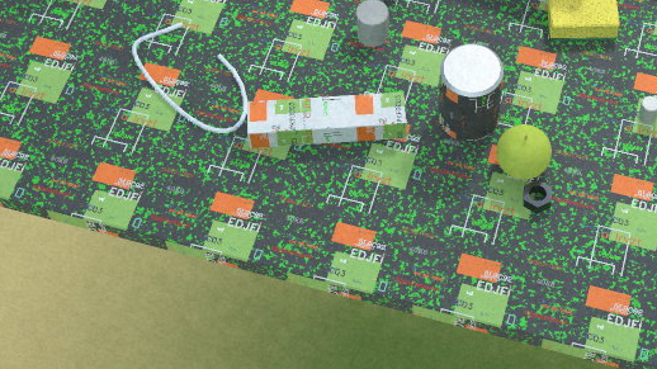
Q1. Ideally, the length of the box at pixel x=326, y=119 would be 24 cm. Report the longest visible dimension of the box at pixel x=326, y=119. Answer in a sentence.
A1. The overall length of the box at pixel x=326, y=119 works out to 19 cm.

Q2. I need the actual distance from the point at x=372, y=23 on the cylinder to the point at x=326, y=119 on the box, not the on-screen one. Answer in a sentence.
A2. Measured point to point, the point at x=372, y=23 on the cylinder and the point at x=326, y=119 on the box are 14 cm apart.

